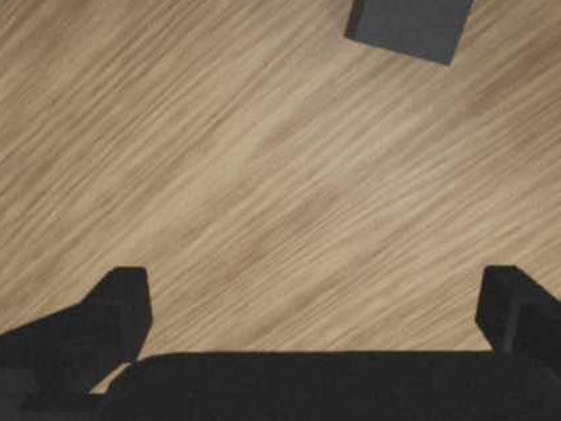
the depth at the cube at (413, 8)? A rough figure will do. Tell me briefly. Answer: Looks like 28 centimeters.
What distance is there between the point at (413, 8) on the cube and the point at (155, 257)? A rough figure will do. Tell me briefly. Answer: ~28 centimeters
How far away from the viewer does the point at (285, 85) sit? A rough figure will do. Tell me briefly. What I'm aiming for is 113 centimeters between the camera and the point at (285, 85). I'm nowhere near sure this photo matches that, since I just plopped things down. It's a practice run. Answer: 36 centimeters, roughly.
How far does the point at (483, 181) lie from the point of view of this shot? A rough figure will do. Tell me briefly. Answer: Estimated at 38 centimeters.
